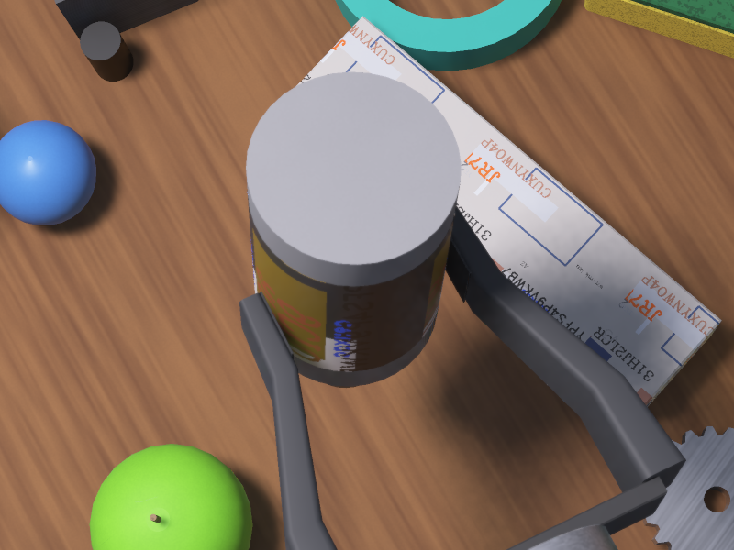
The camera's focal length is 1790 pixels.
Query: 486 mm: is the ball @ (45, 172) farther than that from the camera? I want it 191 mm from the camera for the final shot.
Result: Yes
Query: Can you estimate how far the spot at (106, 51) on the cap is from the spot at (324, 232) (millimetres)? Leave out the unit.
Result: 272
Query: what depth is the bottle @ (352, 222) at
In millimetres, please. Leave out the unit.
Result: 488
